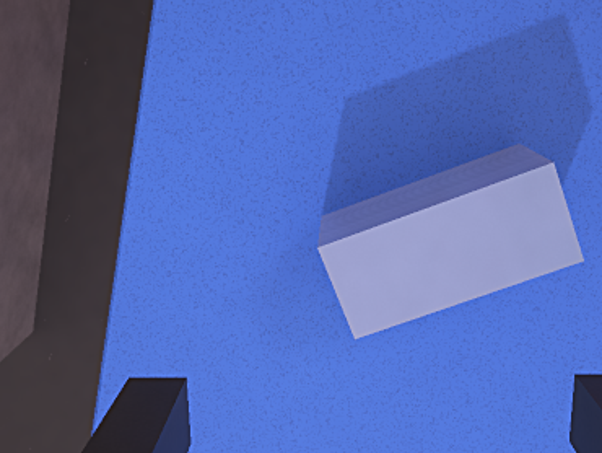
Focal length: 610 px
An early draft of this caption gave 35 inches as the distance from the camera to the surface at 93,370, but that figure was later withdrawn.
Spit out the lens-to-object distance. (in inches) 46
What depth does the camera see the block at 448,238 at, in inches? 10
